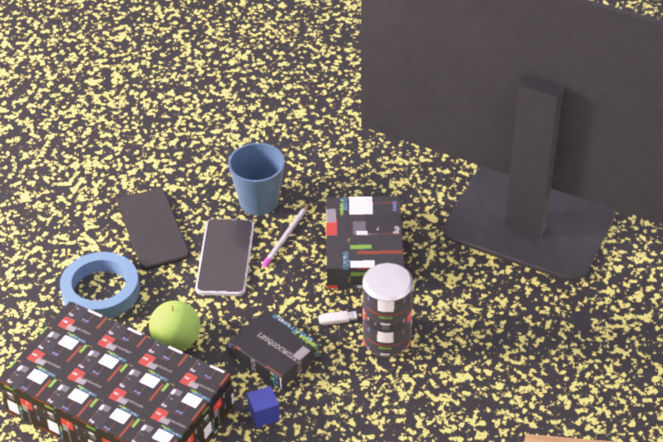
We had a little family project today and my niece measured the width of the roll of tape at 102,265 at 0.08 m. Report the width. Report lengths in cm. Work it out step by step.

Physical span = 8.0 cm, as given
There's nothing to calculate: the width is 8.0 cm.
